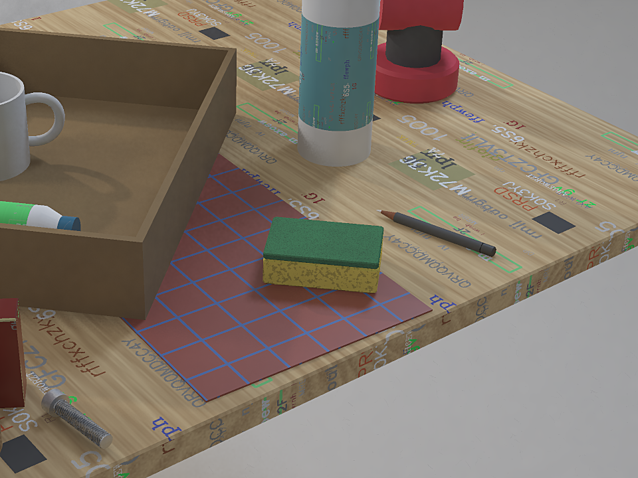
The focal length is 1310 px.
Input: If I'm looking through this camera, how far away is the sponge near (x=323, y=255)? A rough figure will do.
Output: Approximately 1.12m
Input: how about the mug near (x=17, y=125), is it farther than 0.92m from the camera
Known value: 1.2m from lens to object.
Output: Yep
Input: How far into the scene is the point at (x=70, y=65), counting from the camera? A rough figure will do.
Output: Approximately 1.35m
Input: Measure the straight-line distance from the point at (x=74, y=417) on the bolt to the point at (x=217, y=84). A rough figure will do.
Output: Approximately 0.44m
